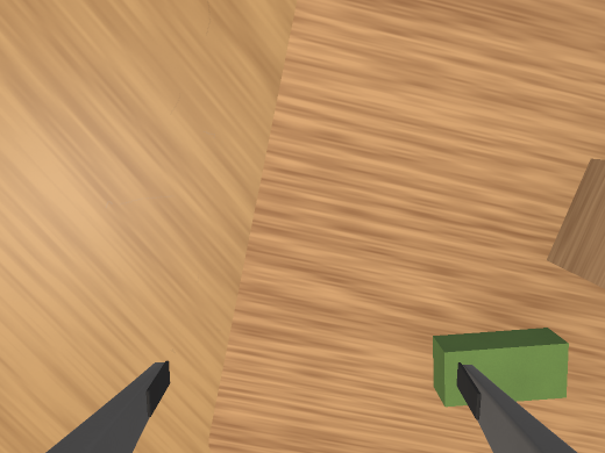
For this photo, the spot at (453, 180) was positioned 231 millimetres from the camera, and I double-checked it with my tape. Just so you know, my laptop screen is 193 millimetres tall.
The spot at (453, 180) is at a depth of 231 millimetres.
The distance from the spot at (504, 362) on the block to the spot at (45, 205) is 244 millimetres.
